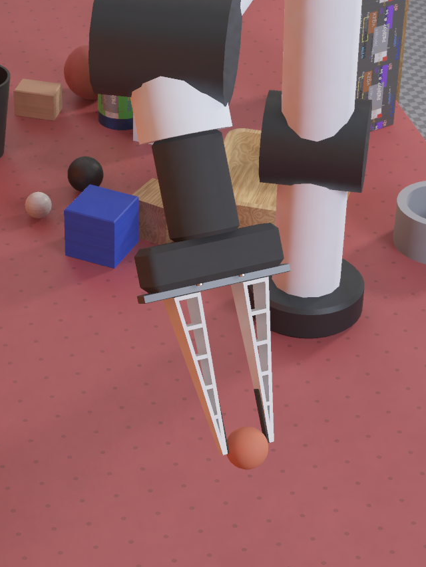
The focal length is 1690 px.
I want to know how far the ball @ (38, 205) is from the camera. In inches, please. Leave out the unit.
71.1
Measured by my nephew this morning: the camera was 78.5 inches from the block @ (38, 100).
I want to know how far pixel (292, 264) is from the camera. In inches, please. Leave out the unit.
64.3
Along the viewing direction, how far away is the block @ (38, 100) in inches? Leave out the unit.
78.5
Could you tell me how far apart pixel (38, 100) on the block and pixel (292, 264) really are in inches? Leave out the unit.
19.6
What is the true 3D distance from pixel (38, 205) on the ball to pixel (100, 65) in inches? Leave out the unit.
24.9
